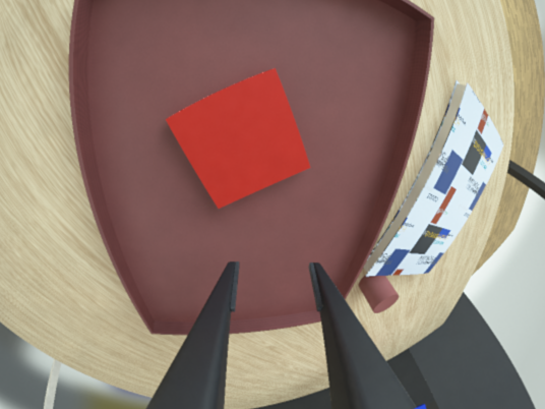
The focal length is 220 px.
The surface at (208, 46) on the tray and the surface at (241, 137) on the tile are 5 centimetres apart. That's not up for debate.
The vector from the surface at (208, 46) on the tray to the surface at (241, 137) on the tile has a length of 5 centimetres.
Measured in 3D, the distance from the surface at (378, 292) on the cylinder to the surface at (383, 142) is 14.6 centimetres.
